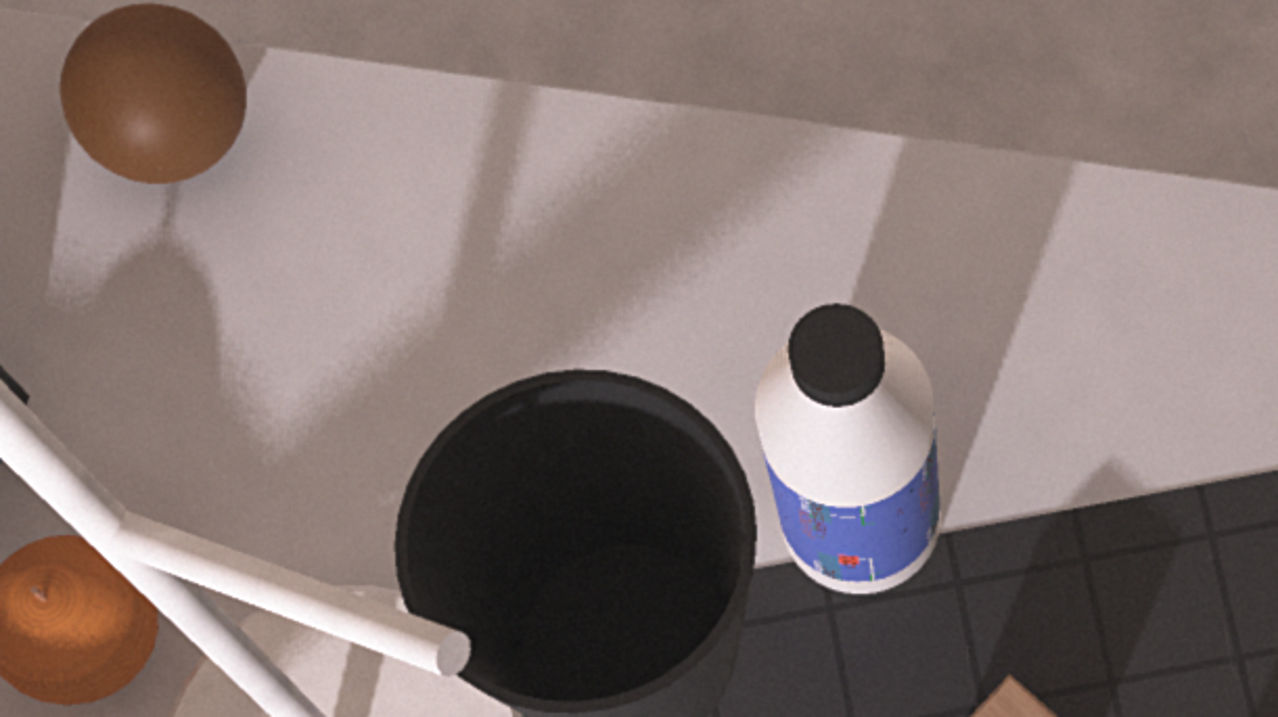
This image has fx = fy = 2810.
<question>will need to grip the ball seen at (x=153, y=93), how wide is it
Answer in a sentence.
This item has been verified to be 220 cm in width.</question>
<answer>Roughly 6.5 cm. The 220 cm figure must have the wrong number or unit.</answer>
